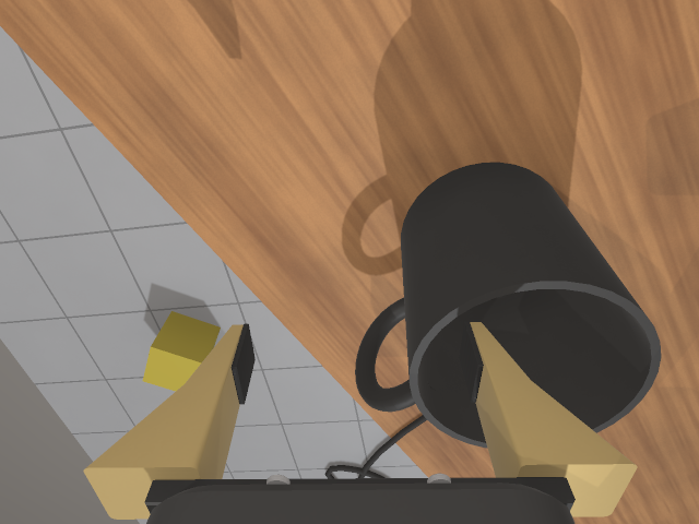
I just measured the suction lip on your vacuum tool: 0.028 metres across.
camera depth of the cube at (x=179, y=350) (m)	0.265
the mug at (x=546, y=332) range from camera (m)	0.223
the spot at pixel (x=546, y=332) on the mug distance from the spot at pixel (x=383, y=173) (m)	0.11
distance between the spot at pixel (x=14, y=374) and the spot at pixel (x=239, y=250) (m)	1.955
